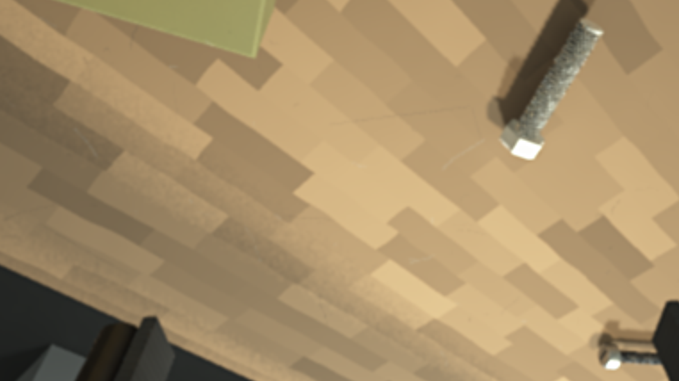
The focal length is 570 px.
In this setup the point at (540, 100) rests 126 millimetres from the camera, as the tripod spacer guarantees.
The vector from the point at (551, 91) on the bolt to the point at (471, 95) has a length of 19 millimetres.
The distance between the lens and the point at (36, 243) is 171 millimetres.
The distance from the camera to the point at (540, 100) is 126 millimetres.
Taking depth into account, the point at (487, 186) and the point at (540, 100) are 31 millimetres apart.
